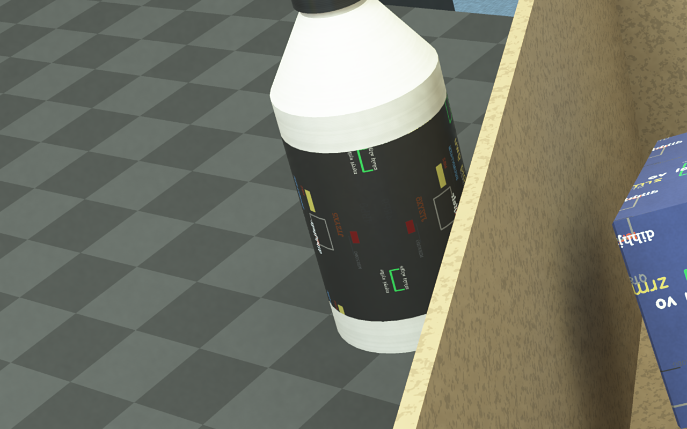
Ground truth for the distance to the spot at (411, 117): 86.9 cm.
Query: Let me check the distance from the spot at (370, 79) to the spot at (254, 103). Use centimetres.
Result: It comes to 40 centimetres.
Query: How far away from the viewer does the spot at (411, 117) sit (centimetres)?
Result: 86.9 centimetres.
